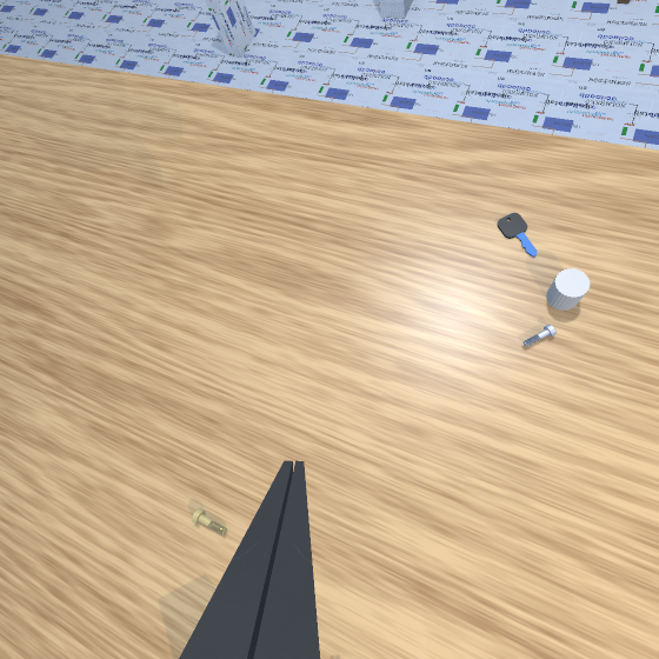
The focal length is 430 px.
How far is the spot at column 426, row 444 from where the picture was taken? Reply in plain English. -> The distance from the camera to the spot at column 426, row 444 is 33.2 cm.
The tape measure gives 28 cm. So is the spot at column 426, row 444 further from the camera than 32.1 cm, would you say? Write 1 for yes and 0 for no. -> 0
